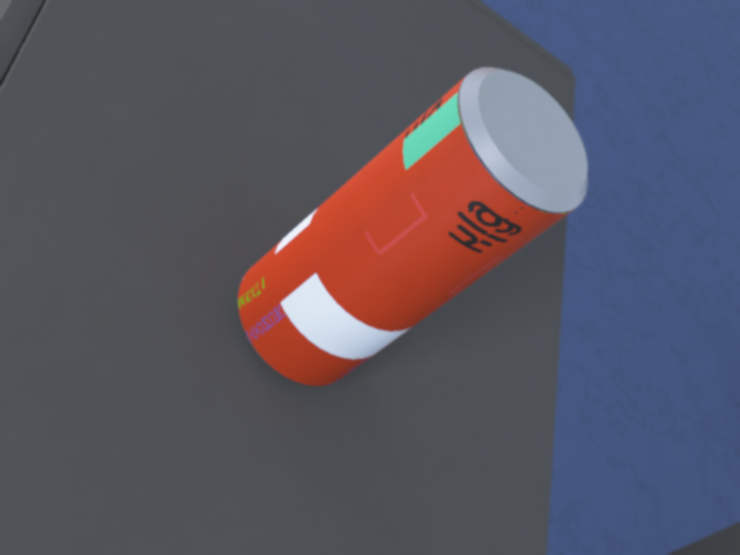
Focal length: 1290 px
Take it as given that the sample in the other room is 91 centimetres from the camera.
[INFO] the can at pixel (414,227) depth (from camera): 40 centimetres
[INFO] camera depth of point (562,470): 287 centimetres
